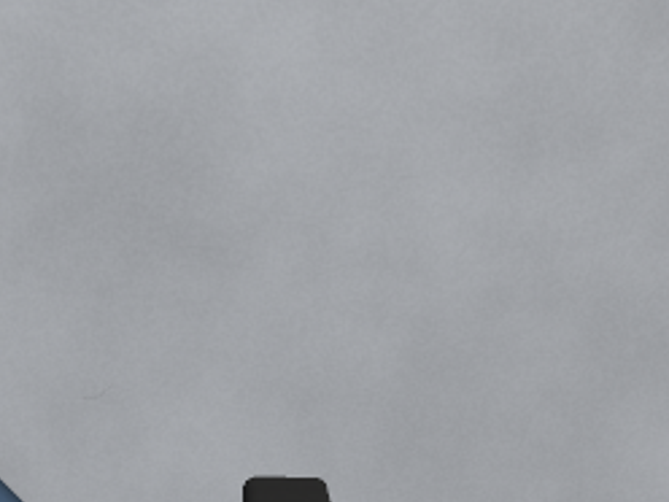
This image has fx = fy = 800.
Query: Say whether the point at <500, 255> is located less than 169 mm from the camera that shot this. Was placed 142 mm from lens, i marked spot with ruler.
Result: Yes
